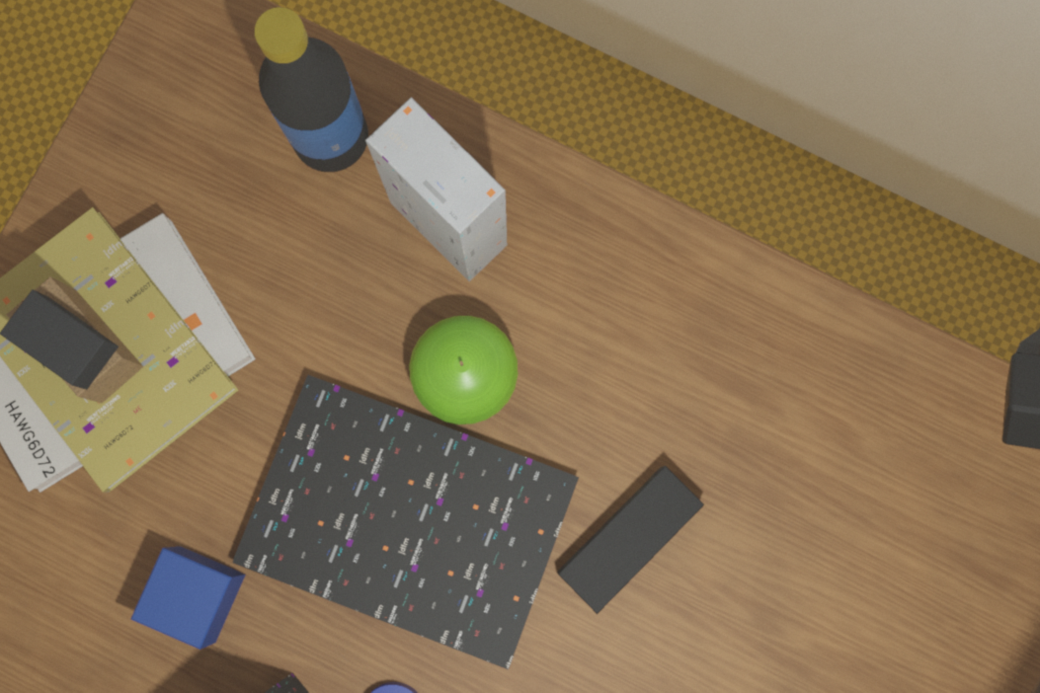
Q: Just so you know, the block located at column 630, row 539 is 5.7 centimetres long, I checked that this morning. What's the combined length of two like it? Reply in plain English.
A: Going by the figure you gave, it's 11.4 centimetres.
